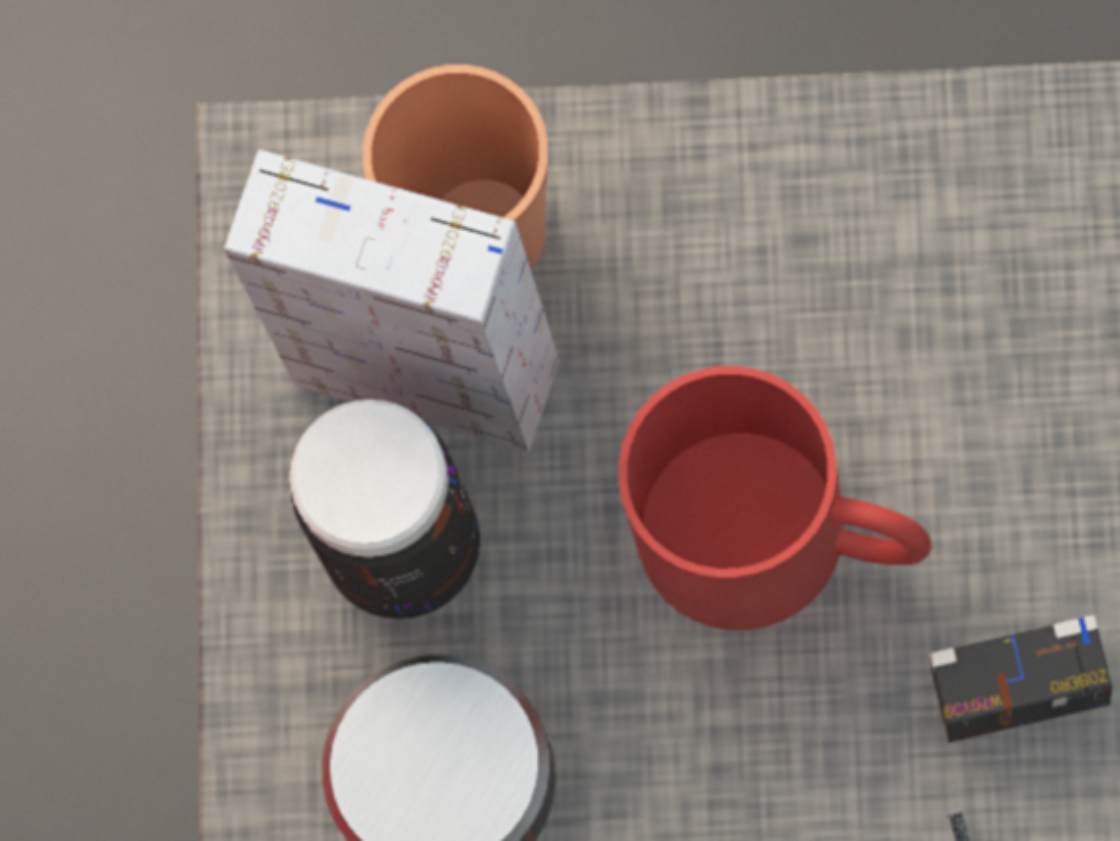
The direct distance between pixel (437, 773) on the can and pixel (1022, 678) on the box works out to 0.7 feet.
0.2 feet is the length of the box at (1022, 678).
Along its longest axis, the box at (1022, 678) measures 0.2 feet.
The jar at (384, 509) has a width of 0.2 feet.
